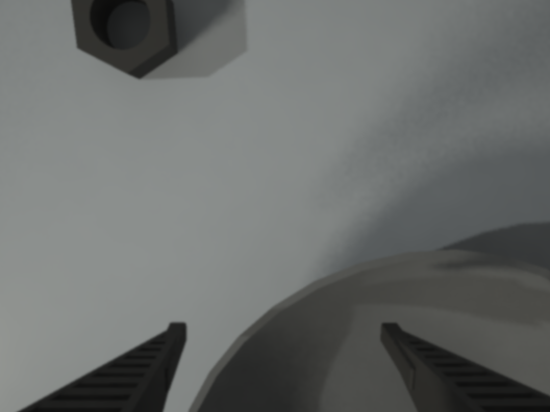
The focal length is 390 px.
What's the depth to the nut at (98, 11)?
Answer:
14 cm
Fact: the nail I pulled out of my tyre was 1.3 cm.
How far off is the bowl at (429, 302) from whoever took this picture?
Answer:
16.9 cm
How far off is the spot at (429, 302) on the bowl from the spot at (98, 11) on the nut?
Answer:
17.3 cm
